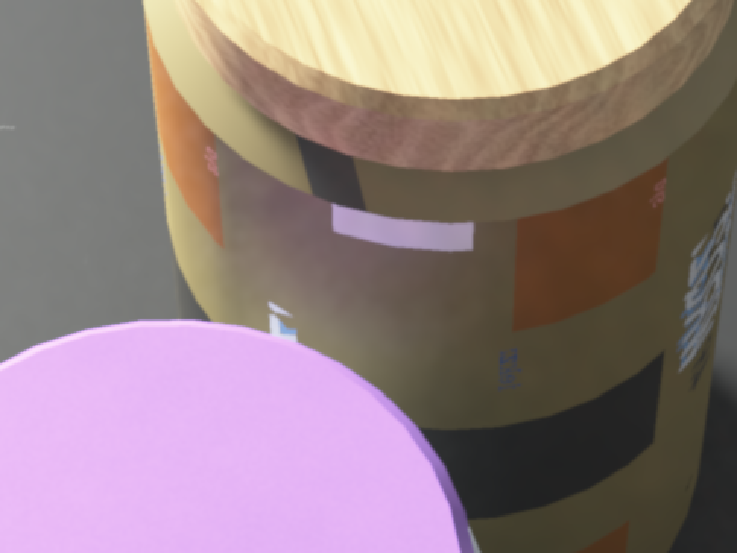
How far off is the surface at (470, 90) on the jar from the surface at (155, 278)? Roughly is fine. Measured in 3D, the distance from the surface at (470, 90) on the jar to the surface at (155, 278) is 0.18 metres.
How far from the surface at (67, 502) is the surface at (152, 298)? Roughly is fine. In the real scene, the surface at (152, 298) and the surface at (67, 502) are separated by 0.15 metres, point to point.
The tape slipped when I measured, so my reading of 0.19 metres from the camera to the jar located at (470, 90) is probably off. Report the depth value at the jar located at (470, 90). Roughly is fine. In camera coordinates, the jar located at (470, 90) has a depth of 0.43 metres.
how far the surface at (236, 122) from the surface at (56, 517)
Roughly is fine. Measured point to point, the surface at (236, 122) and the surface at (56, 517) are 0.06 metres apart.
